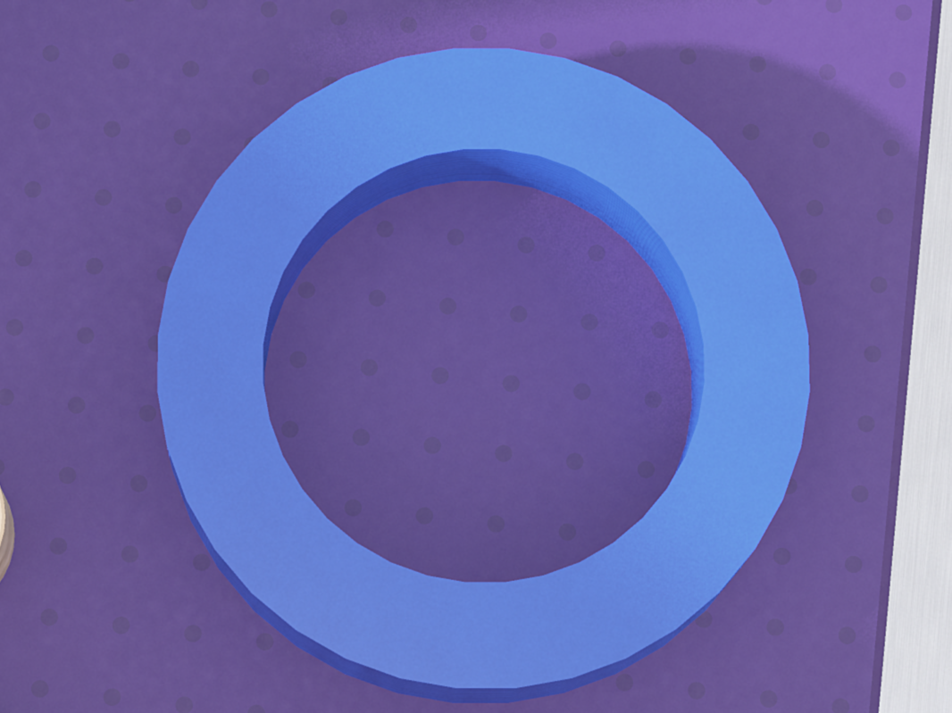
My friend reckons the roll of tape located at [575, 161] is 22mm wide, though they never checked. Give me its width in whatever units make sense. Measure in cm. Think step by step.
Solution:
Depth ≈ 69.1 cm
Edges: (158, 376), (808, 376)
Apparent size = 808 - 158 = 650 px
Focal length ≈ 4030 px
Physical size = depth * apparent size / focal length = 69.1 * 650 / 4030 = 11.1 cm
